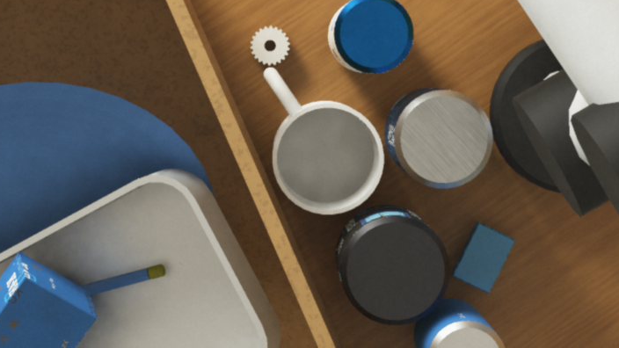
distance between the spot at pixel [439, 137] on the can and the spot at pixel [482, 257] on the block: 0.14 metres.
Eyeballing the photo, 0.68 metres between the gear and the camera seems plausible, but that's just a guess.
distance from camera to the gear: 1.45 metres.
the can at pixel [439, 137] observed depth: 1.35 metres.
